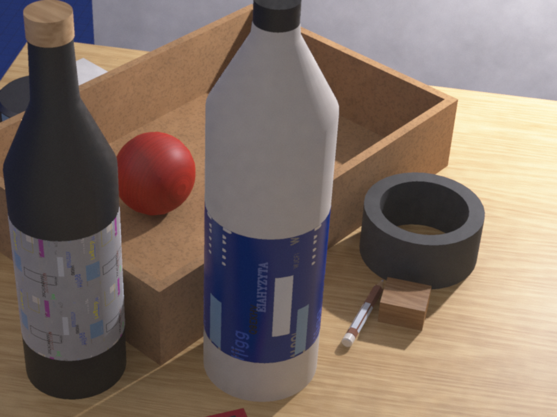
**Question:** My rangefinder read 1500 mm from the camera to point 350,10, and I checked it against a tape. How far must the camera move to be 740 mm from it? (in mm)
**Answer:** 760

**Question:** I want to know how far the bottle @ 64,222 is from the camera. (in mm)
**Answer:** 777

